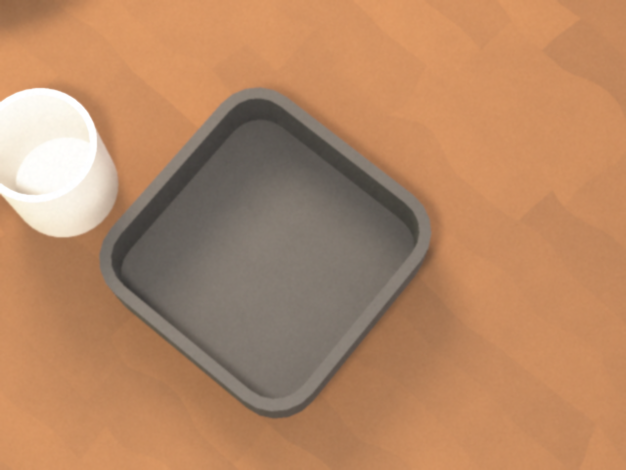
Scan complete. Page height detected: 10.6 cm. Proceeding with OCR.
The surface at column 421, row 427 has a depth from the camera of 76.6 cm.
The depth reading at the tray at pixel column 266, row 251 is 79 cm.
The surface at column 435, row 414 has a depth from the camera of 76.8 cm.
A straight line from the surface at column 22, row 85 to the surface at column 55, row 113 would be 7.2 cm long.
